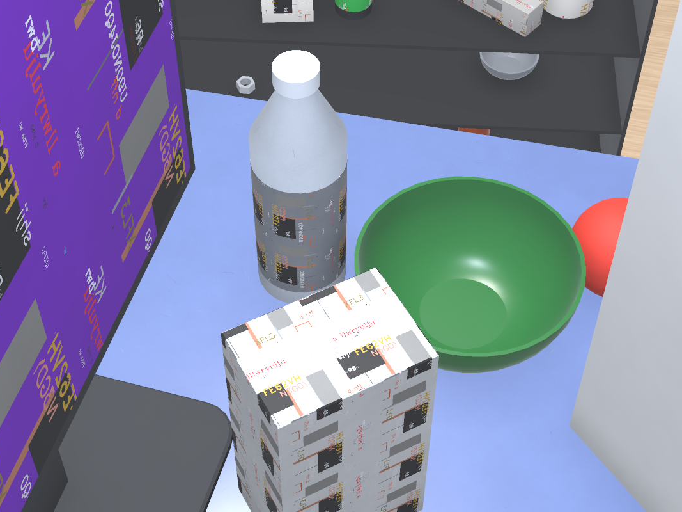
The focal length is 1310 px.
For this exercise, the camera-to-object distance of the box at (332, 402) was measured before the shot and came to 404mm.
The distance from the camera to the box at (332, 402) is 404mm.
